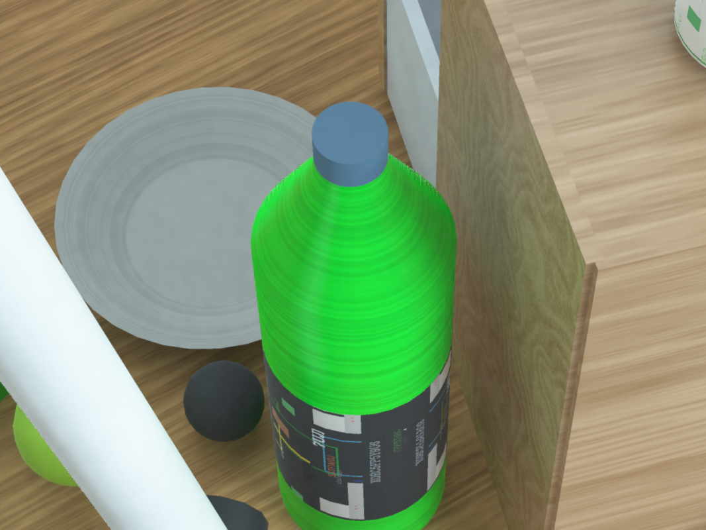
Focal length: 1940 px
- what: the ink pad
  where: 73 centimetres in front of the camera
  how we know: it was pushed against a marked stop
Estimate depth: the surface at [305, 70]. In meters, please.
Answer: 1.165
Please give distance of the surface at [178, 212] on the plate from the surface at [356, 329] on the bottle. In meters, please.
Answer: 0.327
